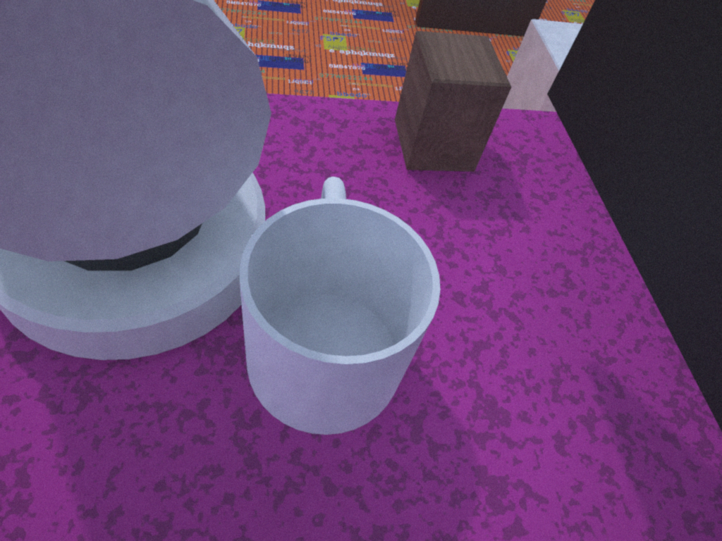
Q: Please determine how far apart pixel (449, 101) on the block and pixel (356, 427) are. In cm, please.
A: 19.7
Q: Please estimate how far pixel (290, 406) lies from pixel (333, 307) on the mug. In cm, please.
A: 7
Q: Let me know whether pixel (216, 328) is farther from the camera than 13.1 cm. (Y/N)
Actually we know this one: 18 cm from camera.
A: Y
